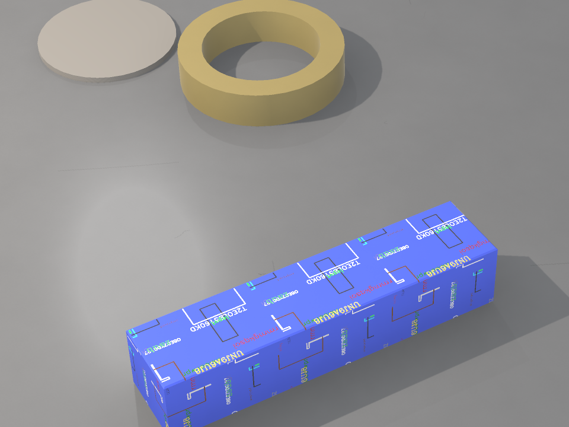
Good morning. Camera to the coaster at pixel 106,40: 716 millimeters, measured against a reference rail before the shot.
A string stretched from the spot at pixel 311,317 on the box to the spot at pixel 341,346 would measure 20 millimeters.
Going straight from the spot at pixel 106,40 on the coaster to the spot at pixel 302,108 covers 113 millimeters.
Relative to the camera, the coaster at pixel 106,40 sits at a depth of 716 millimeters.
